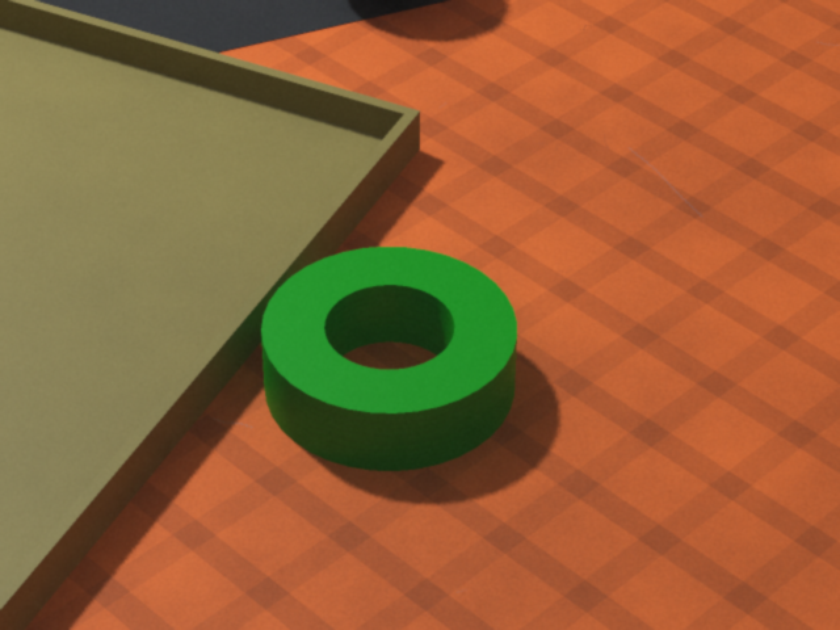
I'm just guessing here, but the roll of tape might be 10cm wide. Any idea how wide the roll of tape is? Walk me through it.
Depth ≈ 56.0 cm
Endpoints: (263, 358), (515, 358)
Size in the image = 515 − 263 = 252 px
Focal length ≈ 2320 px
Physical size = depth × size in the image / focal length = 56.0 × 252 / 2320 = 6.1 cm
